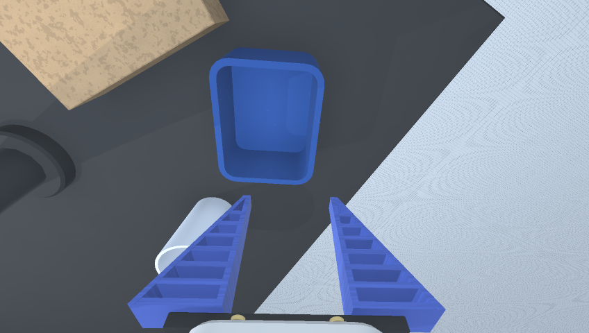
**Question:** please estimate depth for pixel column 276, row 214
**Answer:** about 0.35 metres

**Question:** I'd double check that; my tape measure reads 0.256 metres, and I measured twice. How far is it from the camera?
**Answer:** 0.256 metres

